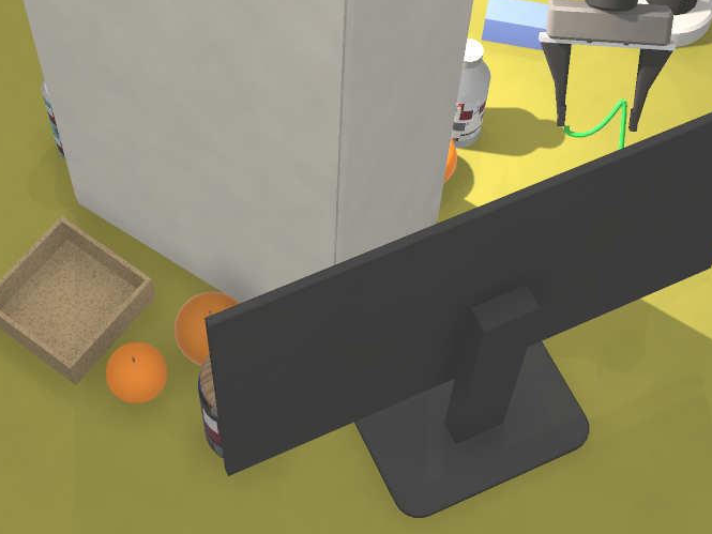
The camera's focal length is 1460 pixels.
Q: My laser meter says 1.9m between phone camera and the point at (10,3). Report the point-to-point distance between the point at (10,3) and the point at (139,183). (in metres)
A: 0.45m
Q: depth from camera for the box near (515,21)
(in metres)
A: The depth is 1.85m.
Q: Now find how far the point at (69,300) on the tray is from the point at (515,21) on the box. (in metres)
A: I get 0.66m.
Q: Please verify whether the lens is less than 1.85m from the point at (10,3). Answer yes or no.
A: No
